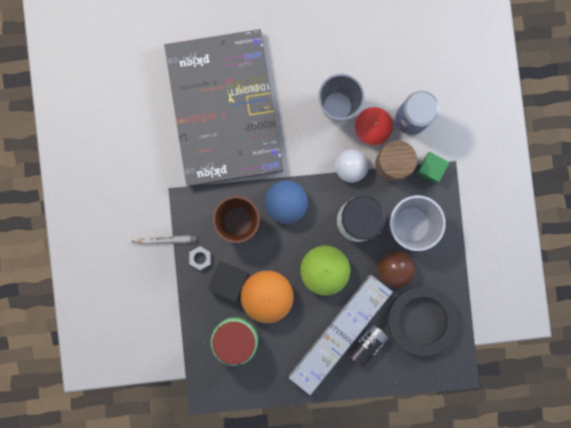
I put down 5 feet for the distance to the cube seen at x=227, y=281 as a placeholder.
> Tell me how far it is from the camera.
Approximately 6 feet
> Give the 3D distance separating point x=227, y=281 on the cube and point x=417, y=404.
Approximately 3 feet
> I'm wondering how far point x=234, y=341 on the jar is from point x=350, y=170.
Approximately 1 foot
